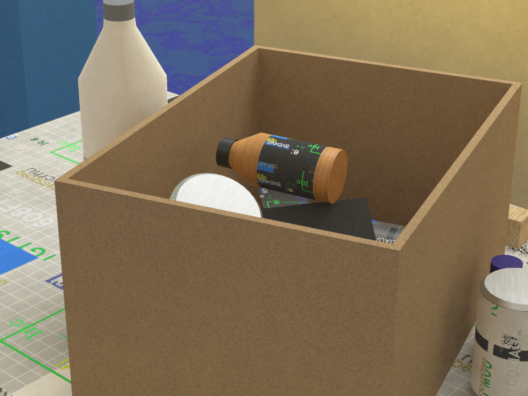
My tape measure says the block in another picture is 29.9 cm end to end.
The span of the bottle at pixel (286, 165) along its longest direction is 12.9 cm.
